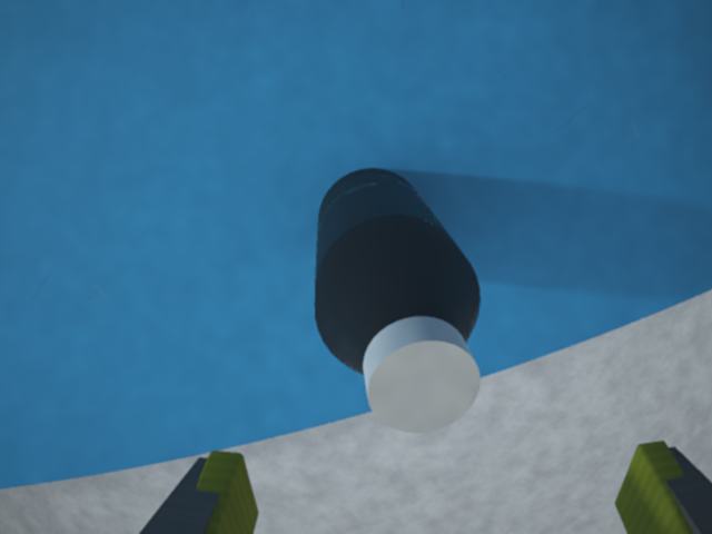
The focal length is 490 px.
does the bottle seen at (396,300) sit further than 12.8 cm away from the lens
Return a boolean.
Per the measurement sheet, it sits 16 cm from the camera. True
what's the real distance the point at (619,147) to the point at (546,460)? 139.7 cm
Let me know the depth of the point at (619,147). 29.7 cm
